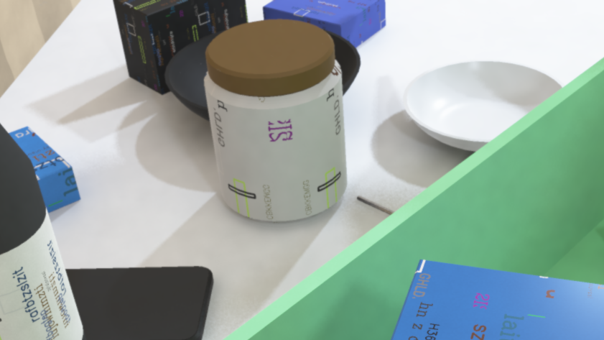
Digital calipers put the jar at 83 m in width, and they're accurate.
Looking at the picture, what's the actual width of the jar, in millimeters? I think there's been a mix-up: it looks like 83 mm, not 83 m.
